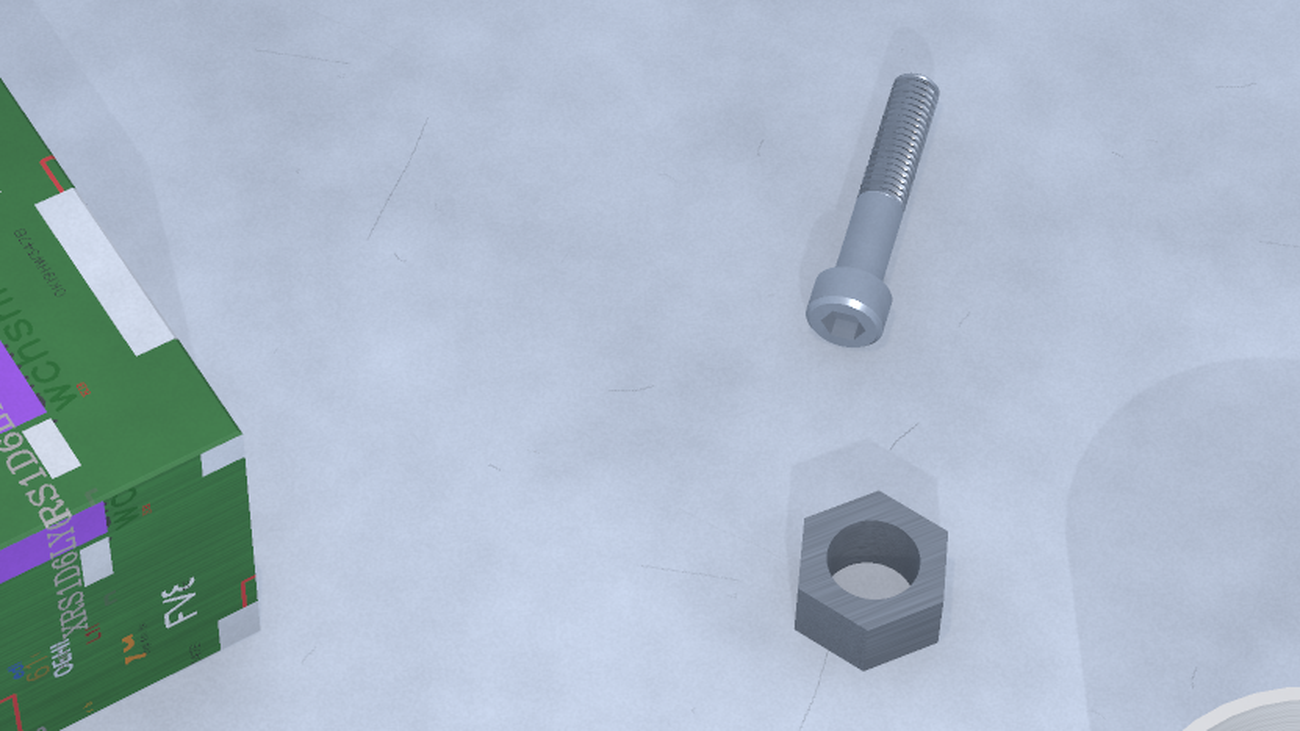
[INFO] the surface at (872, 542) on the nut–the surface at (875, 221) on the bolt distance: 86 mm
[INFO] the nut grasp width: 32 mm
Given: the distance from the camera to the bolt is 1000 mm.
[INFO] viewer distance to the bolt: 1000 mm
